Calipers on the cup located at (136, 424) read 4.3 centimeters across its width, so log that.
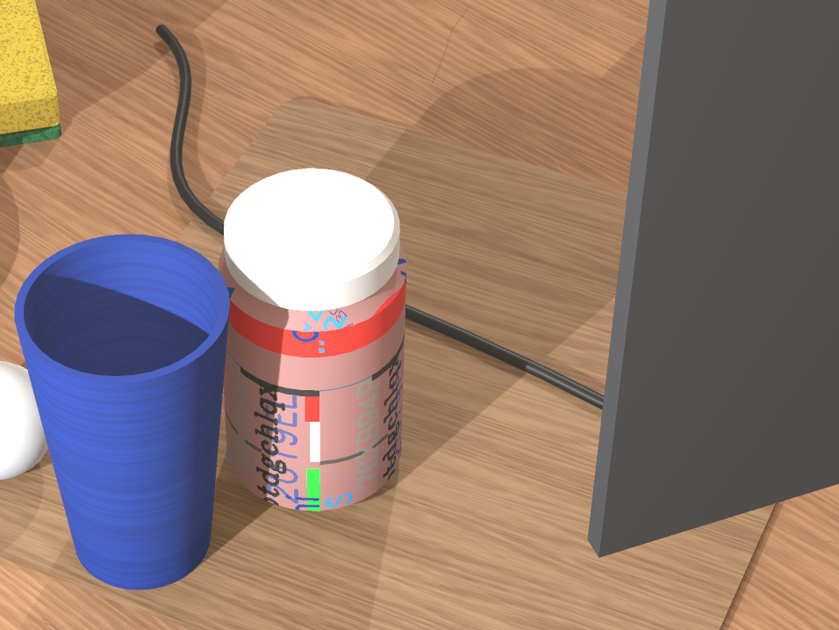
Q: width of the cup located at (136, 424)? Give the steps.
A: Real size ≈ 4.3 cm, as given
So the width is 4.3 cm.
